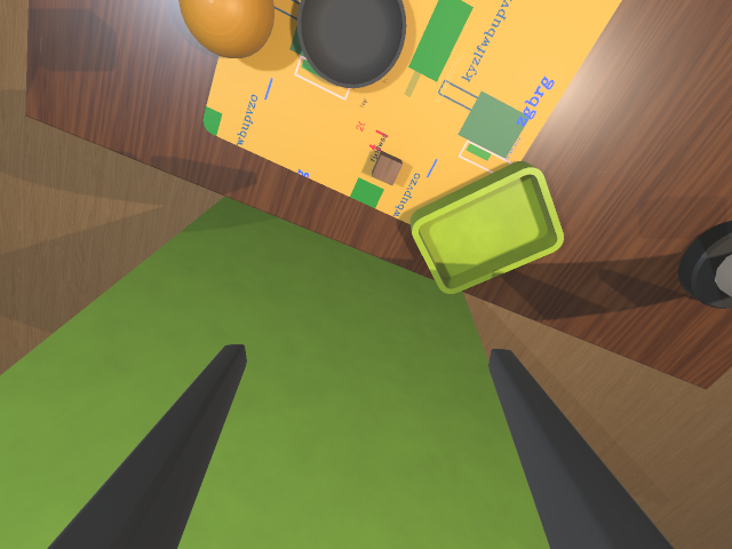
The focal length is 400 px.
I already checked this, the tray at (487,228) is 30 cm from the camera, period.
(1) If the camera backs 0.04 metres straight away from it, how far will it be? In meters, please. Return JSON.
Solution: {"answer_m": 0.34}
